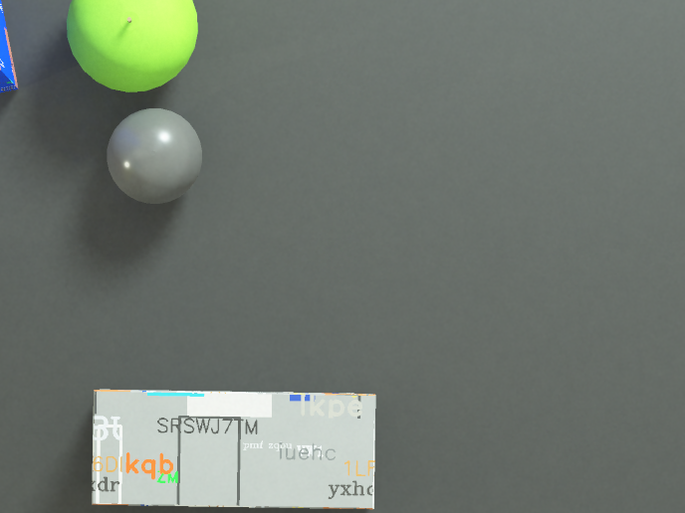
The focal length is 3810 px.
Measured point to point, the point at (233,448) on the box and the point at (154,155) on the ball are 0.18 m apart.
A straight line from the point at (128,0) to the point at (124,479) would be 0.28 m long.
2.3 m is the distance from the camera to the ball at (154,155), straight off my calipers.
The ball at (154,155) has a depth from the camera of 2.3 m.
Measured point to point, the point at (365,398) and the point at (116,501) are 0.16 m apart.
